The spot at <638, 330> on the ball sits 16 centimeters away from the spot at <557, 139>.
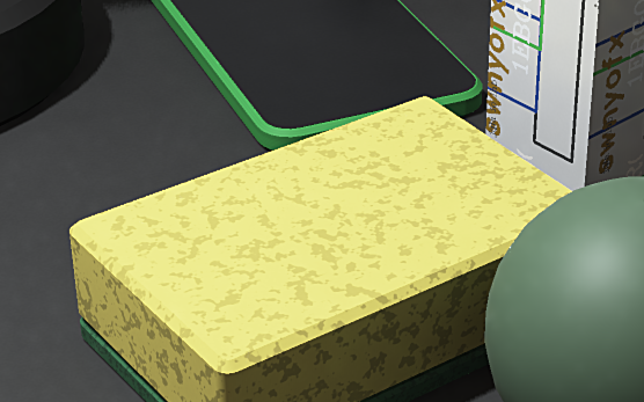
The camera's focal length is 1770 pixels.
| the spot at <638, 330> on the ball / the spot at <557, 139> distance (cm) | 16 |
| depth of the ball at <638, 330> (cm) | 42 |
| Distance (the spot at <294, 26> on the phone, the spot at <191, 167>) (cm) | 9 |
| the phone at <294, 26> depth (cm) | 67 |
